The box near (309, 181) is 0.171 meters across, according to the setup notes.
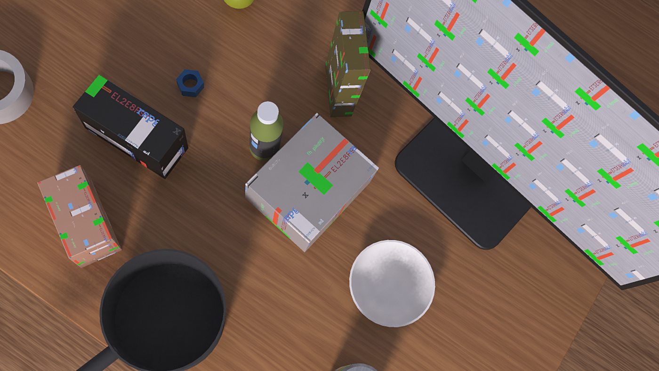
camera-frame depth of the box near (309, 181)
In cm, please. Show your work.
Physical size ≈ 17.1 cm, as given
Edge pixels: (271, 221), (347, 140)
Size in pixels = √((347 − 271)² + (221 − 140)²) = 111 px
Focal length ≈ 700 px
Distance = focal length × physical size / size in pixels = 700 × 17.1 / 111 = 107.8 cm
